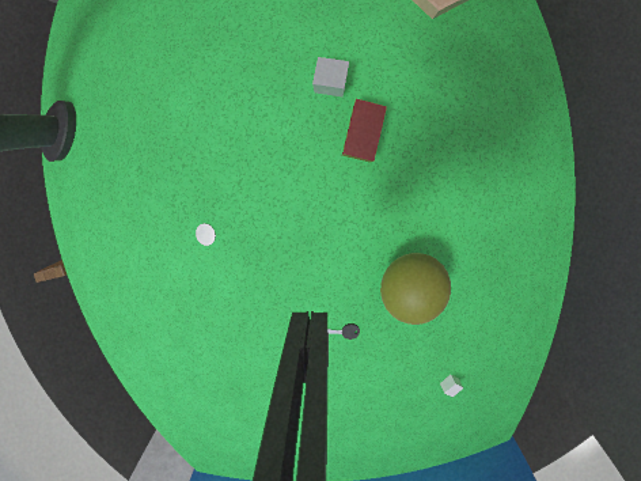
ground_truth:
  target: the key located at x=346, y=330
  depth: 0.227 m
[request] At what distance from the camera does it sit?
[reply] 0.227 m.
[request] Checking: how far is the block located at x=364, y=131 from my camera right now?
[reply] 0.165 m.
